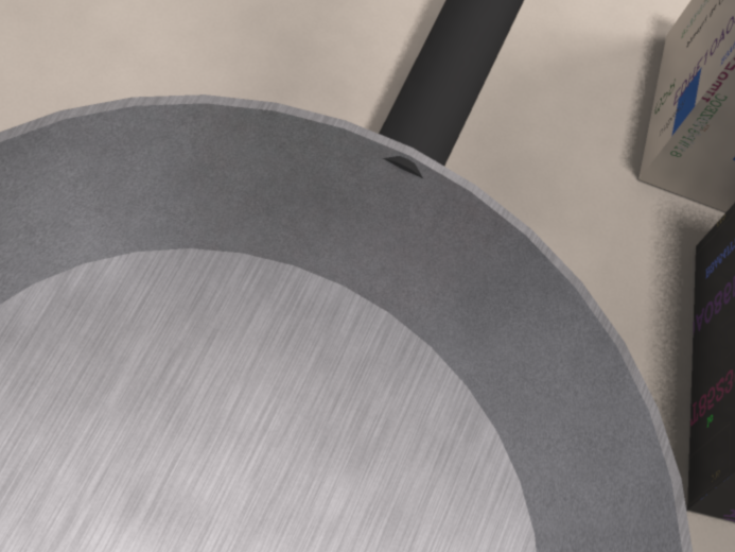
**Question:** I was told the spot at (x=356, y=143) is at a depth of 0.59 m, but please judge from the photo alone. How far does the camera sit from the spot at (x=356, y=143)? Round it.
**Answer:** 0.44 m.

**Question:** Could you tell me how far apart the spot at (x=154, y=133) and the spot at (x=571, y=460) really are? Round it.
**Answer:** 0.15 m.

